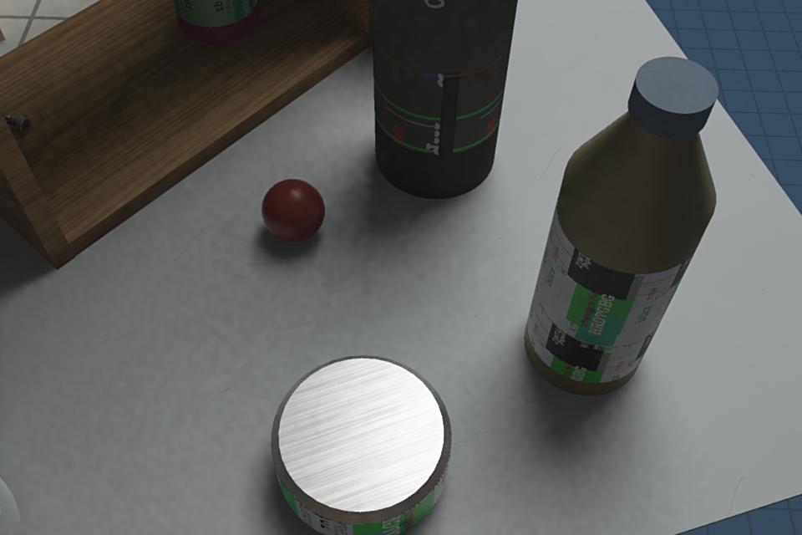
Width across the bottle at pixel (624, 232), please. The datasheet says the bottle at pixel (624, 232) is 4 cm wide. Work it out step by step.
True size = 4.0 cm, as given
There's nothing to calculate: the width is 4.0 cm.
